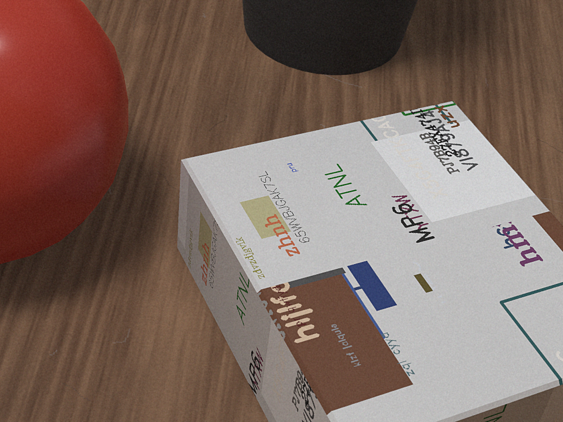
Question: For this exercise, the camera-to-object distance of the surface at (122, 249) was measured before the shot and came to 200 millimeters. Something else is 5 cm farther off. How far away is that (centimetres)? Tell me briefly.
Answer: It works out to 25 cm.

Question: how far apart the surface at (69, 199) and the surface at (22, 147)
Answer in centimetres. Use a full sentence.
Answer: In the real scene, the surface at (69, 199) and the surface at (22, 147) are separated by 1.4 cm, point to point.

